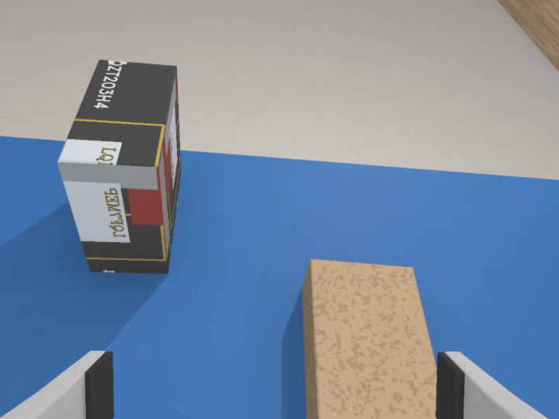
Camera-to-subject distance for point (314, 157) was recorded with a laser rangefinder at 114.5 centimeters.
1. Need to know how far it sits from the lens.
From what you told me, 114.5 centimeters.
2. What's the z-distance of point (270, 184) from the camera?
That's 28.1 centimeters.
